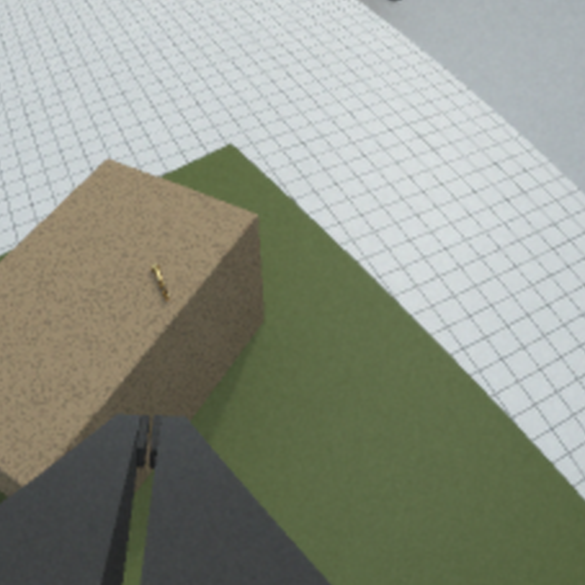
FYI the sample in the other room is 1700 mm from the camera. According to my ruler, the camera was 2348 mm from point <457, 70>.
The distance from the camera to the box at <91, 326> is 435 mm.
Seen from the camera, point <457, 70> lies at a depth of 2348 mm.
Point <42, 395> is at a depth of 400 mm.
